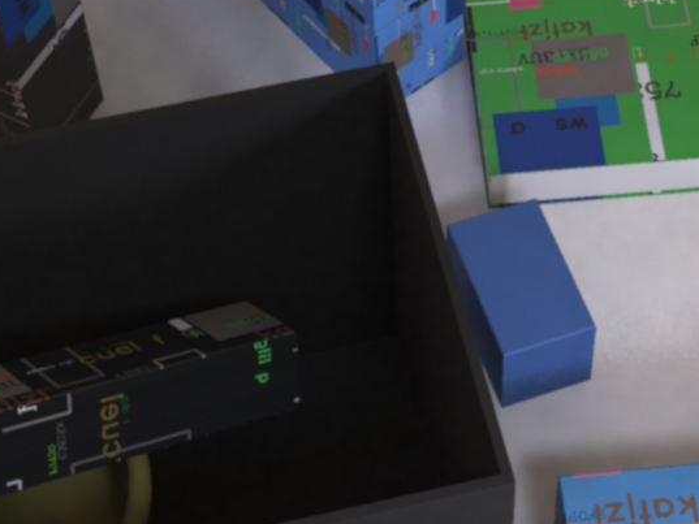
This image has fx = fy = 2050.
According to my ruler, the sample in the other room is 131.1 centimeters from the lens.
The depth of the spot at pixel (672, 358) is 102.4 centimeters.
